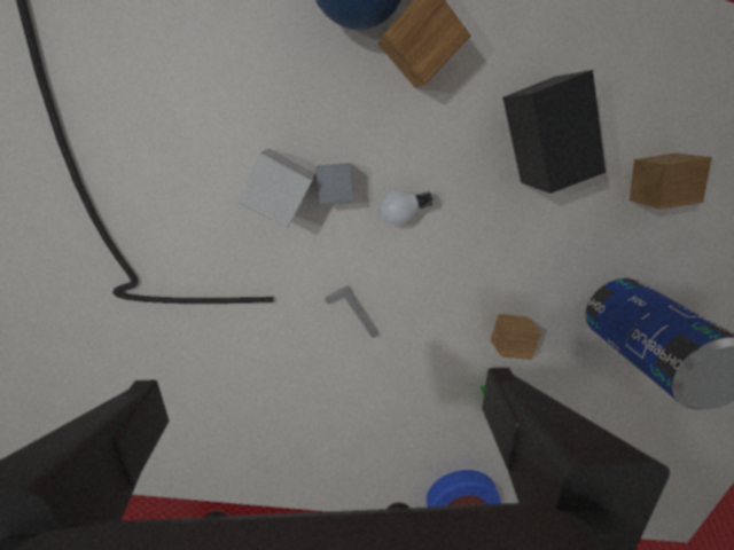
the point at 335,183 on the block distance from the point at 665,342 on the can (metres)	0.289
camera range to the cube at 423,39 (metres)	0.264
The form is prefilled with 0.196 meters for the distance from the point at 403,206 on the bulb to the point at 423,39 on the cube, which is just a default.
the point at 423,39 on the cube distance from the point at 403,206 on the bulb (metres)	0.118
